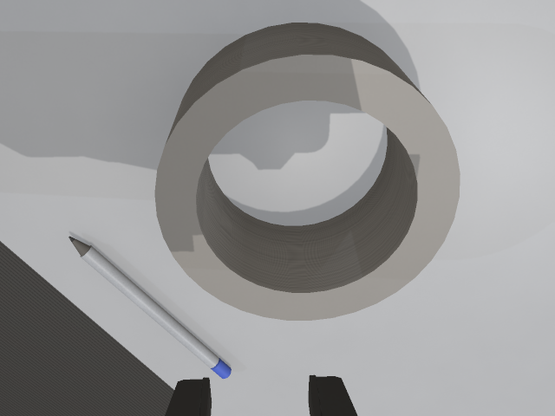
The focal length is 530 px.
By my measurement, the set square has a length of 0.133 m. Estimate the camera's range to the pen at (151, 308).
The range from the camera to the pen at (151, 308) is 0.256 m.

